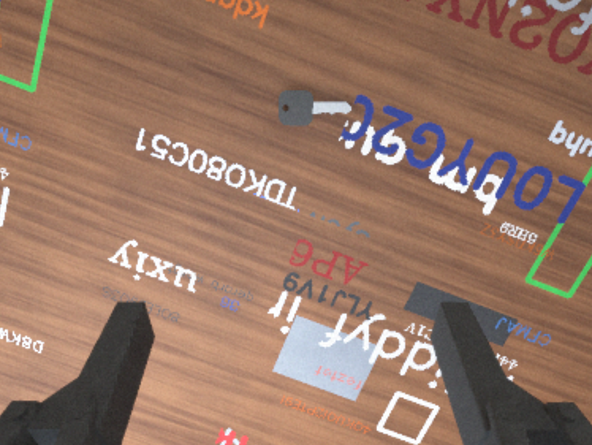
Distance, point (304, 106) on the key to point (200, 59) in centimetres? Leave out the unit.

6.9

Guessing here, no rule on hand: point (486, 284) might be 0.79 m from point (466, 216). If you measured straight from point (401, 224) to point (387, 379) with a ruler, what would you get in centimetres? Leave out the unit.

11.8

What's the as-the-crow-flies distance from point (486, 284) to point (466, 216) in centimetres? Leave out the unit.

5.1

